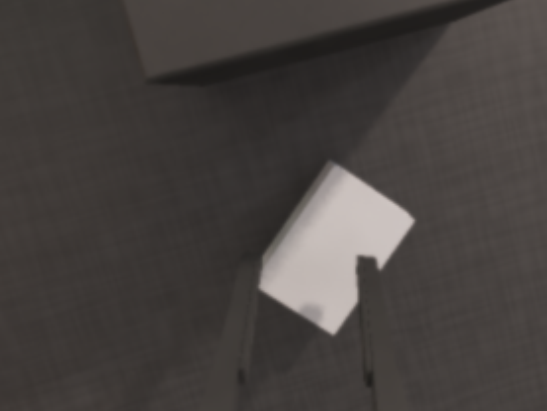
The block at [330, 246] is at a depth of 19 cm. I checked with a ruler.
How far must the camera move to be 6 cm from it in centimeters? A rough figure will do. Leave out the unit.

13

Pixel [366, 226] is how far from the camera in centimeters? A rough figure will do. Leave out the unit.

19

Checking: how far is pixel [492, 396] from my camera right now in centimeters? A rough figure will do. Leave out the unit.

22

